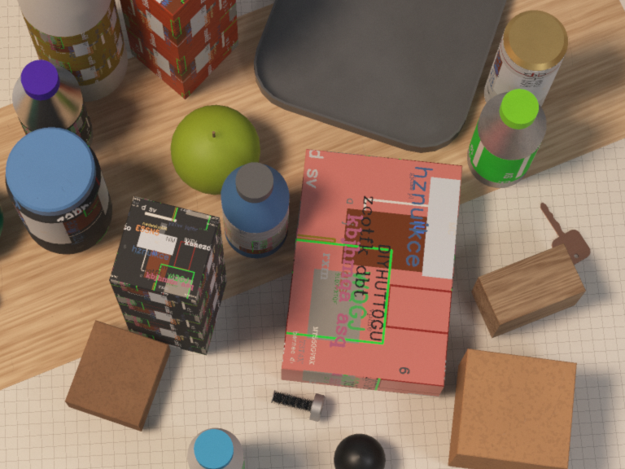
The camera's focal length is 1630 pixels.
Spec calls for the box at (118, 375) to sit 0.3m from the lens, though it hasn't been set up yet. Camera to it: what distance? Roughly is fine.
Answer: 1.4m
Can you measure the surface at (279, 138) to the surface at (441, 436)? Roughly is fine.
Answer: 0.3m
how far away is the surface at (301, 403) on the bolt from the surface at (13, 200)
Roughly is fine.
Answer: 0.3m
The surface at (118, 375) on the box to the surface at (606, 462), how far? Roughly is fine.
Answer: 0.4m
